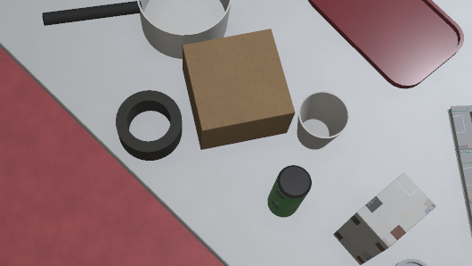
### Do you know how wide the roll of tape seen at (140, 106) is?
11.2 centimetres.

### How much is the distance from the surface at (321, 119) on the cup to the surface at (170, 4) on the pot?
36.4 centimetres.

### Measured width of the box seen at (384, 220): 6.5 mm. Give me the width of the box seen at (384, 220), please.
It looks closer to 6.5 centimetres, so I'd double-check that 6.5 mm.

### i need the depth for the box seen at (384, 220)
92.9 centimetres.

